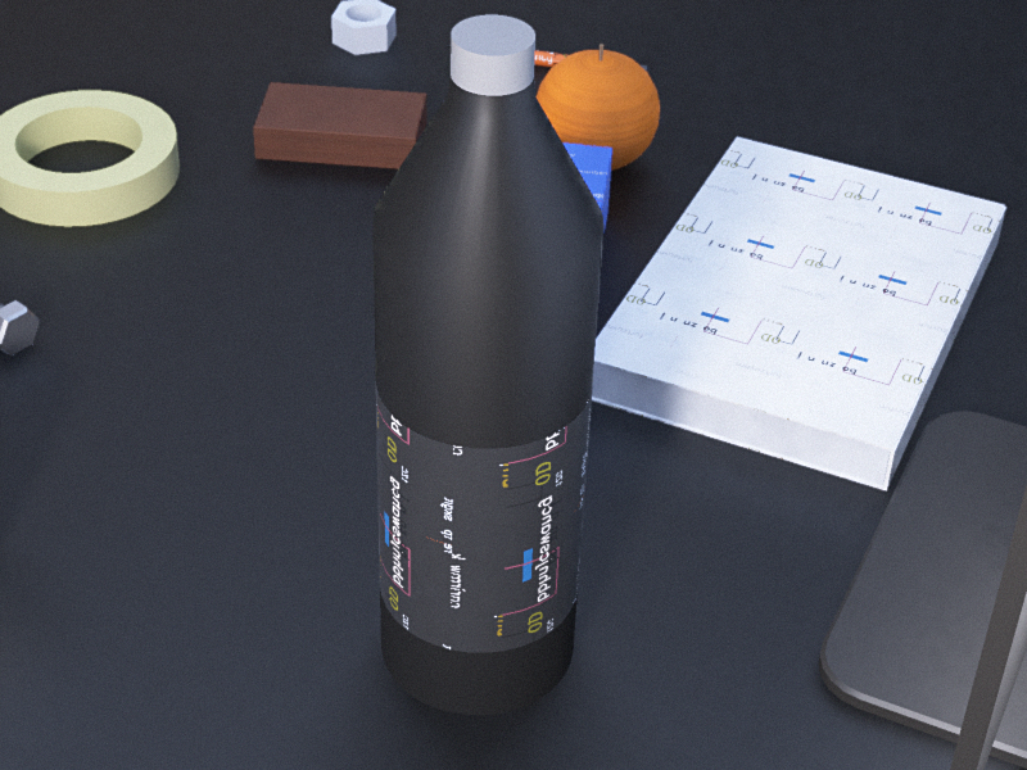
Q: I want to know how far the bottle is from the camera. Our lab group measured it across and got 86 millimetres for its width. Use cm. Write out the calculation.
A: Physical span = 8.6 cm, as given
Opposite edges: (375, 365), (593, 365)
Apparent span = 593 - 375 = 218 px
Focal length ≈ 1900 px
Distance from the camera = focal length · physical span / apparent span = 1900 · 8.6 / 218 = 75.0 cm
